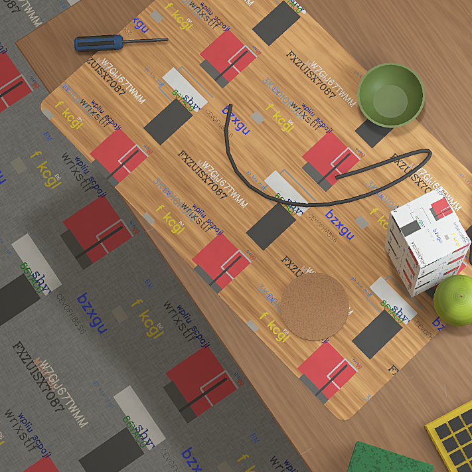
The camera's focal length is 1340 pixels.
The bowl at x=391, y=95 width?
Around 0.09 meters.
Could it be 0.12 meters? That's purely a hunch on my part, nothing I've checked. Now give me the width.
Around 0.09 meters.
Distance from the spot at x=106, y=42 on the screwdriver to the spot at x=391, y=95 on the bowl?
Around 0.39 meters.
